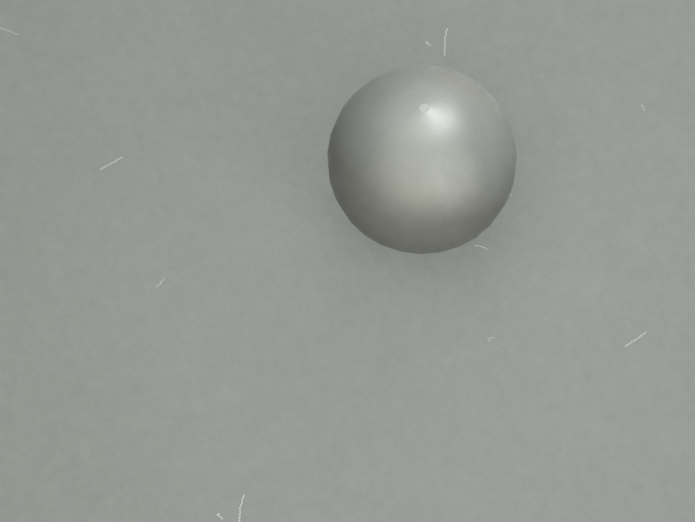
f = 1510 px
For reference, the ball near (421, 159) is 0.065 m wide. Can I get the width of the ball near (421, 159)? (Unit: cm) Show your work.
True size ≈ 6.5 cm (from the question)
No estimate is needed, so the answer is 6.5 cm.
